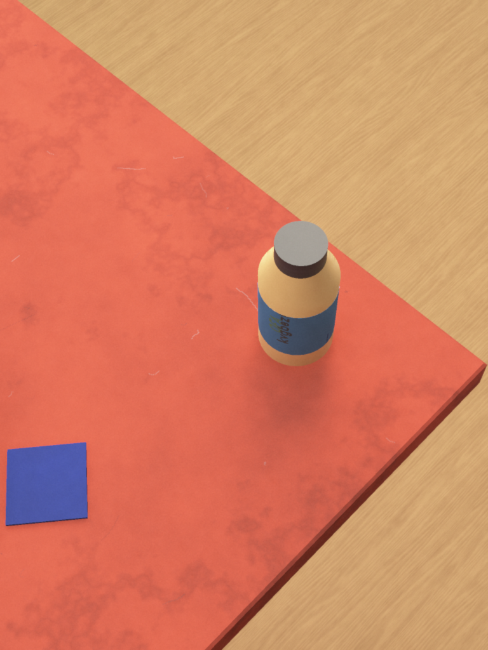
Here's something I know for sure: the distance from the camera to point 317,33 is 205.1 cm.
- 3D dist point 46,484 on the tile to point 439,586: 97.8 cm
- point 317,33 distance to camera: 205.1 cm
